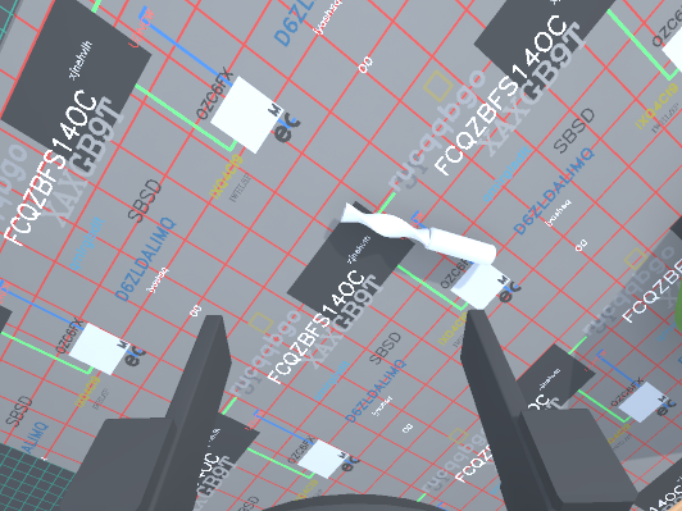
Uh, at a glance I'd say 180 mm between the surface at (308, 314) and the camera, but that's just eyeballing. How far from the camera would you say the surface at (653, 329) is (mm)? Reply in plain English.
The camera sees the surface at (653, 329) at a depth of 280 mm.
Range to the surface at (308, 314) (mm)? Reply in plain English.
Relative to the camera, the surface at (308, 314) sits at a depth of 257 mm.
